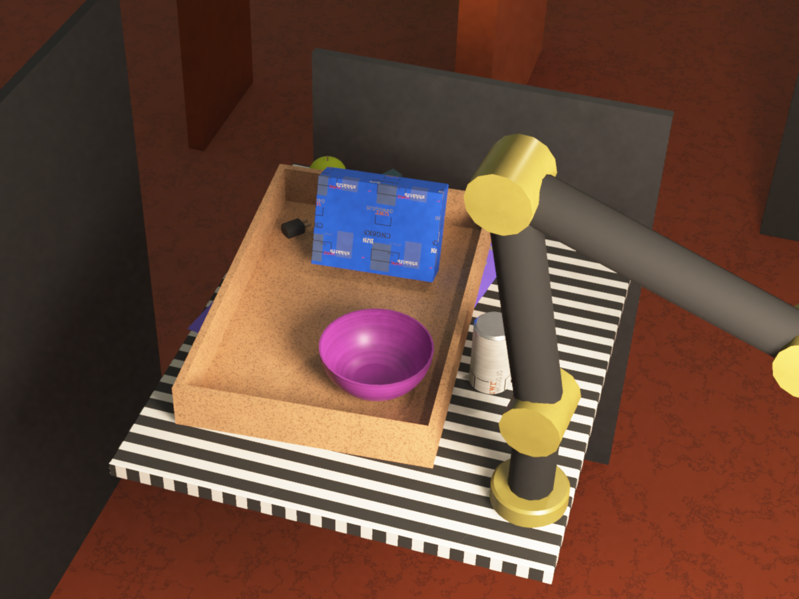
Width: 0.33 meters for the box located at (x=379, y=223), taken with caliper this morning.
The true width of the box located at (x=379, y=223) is 0.33 meters.
